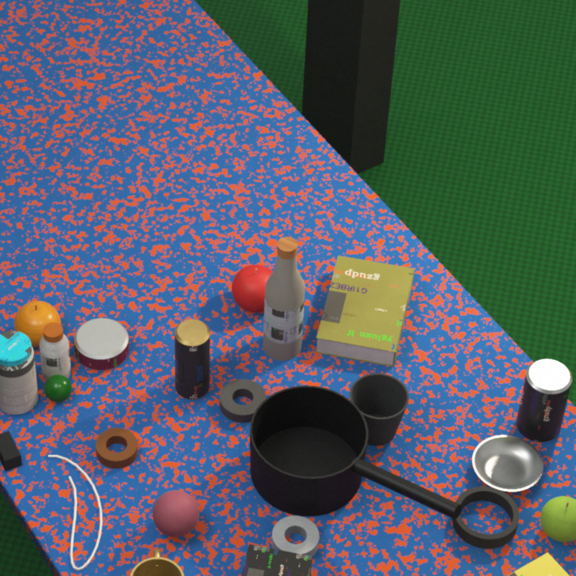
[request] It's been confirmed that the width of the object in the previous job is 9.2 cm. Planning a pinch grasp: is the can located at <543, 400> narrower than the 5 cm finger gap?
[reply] Nope
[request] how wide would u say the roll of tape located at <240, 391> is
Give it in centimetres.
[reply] The roll of tape located at <240, 391>: about 6 cm.
